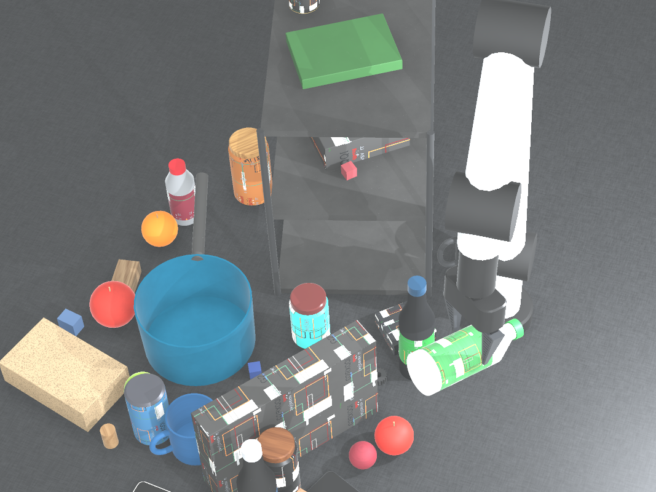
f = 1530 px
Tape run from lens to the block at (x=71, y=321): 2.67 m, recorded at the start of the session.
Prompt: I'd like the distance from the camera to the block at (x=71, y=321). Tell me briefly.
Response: It's 2.67 m away.

